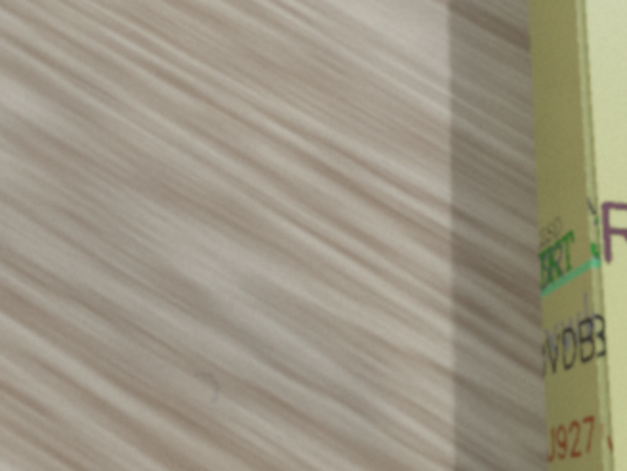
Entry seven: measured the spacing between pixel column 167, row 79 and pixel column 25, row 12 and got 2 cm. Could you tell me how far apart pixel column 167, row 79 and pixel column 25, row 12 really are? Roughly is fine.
2 cm
